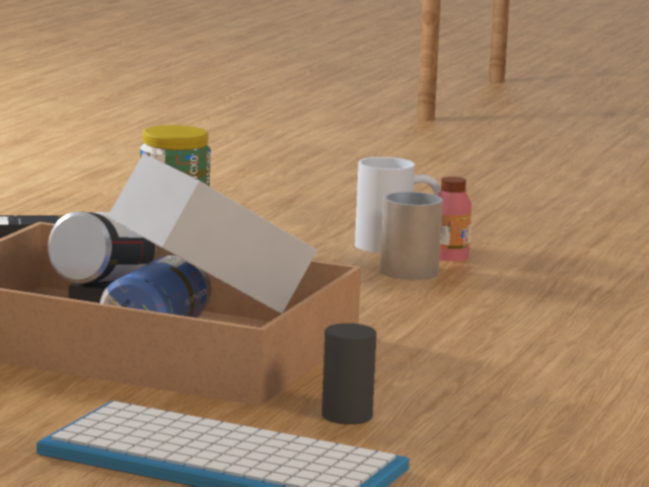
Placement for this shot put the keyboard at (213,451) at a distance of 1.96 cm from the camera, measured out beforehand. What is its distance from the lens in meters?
Roughly 1.96 m. The 1.96 cm figure must have the wrong number or unit.

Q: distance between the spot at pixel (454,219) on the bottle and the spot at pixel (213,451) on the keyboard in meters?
It comes to 0.78 m.

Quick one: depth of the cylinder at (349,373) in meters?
I'd estimate 2.08 m.

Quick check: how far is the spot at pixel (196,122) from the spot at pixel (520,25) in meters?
Roughly 1.22 m in a straight line.

